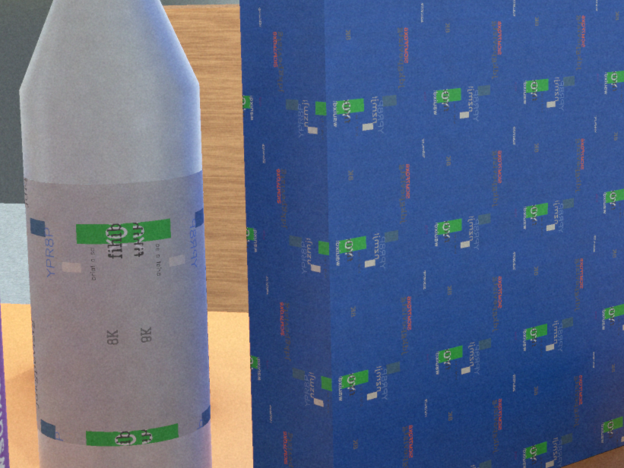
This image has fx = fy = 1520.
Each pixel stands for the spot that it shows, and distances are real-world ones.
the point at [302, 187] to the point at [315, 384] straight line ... 0.081 meters
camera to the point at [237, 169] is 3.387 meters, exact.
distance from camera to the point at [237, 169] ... 3.387 meters
